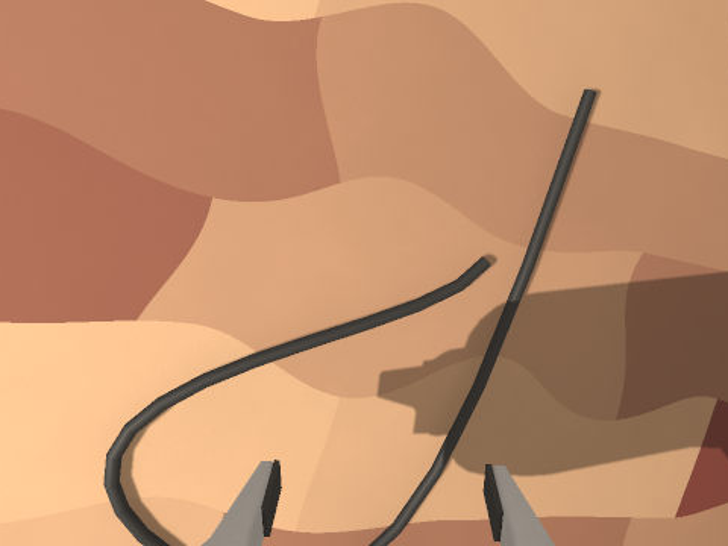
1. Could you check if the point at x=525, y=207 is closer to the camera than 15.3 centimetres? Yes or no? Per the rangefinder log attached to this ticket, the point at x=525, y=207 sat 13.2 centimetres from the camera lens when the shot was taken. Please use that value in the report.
yes
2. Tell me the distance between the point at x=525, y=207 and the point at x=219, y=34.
7.5 centimetres
